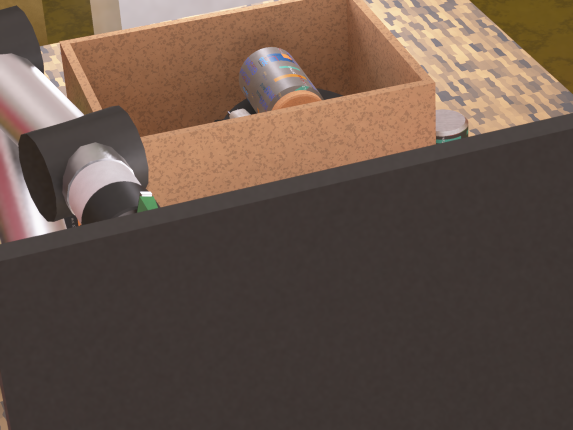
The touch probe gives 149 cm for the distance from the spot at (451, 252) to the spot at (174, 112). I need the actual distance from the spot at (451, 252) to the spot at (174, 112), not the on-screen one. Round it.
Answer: 149 cm.
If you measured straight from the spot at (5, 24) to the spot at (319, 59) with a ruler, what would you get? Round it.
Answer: 80 cm.
